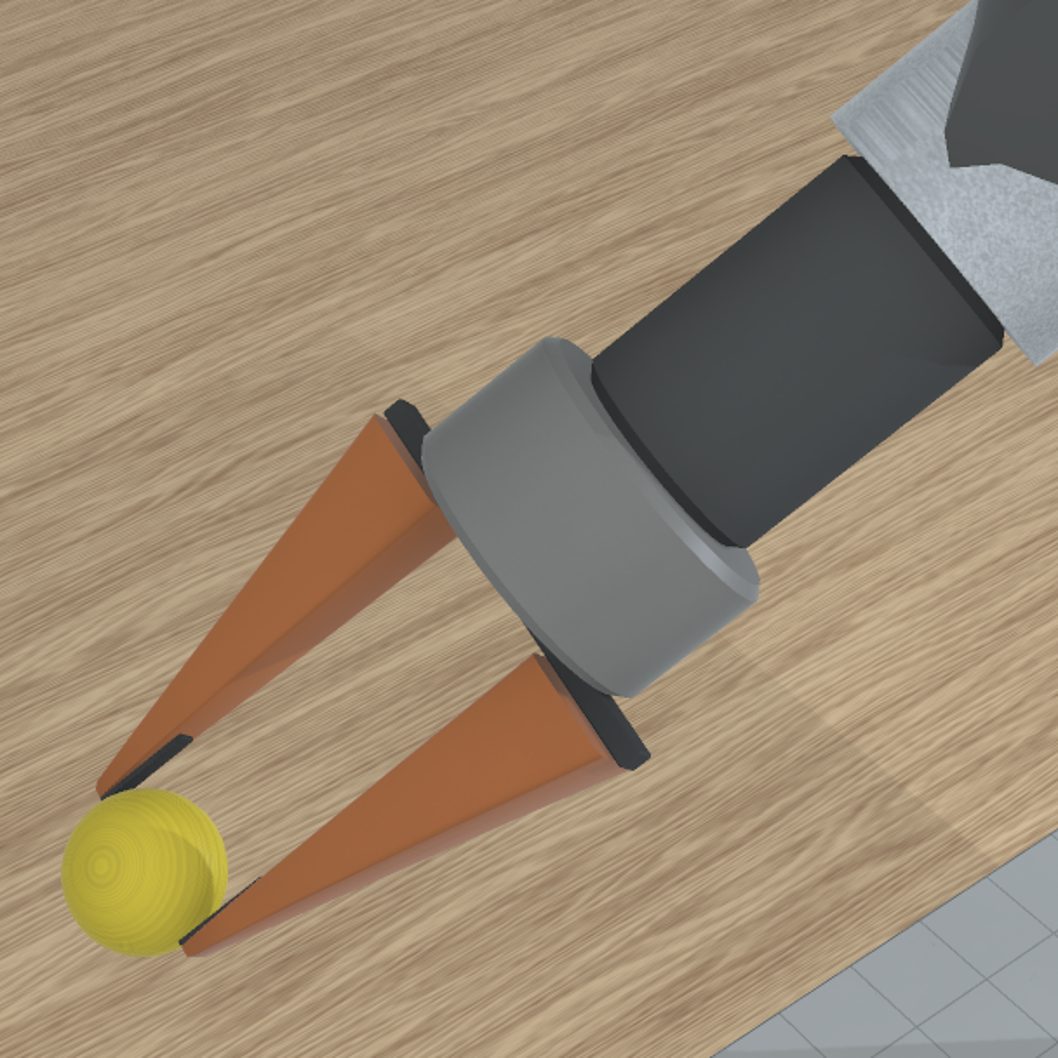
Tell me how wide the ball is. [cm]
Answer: Around 3.9cm across.
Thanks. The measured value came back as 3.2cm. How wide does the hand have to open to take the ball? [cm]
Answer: The answer is 3.2cm.
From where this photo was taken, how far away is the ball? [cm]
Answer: 45.8cm.
